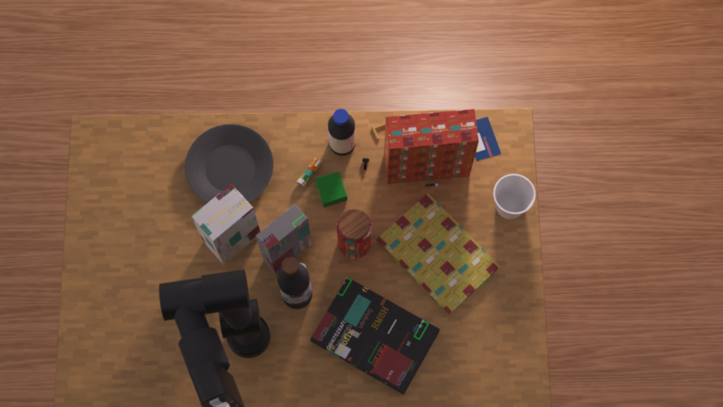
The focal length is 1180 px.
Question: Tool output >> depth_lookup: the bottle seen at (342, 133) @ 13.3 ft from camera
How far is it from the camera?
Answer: 13.3 ft

